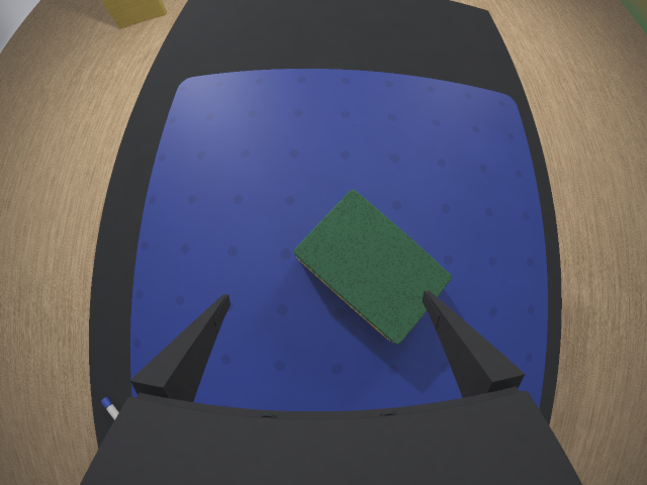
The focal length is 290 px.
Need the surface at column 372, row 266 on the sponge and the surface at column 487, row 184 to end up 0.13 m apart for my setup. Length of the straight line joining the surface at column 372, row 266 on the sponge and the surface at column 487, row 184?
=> About 0.163 m
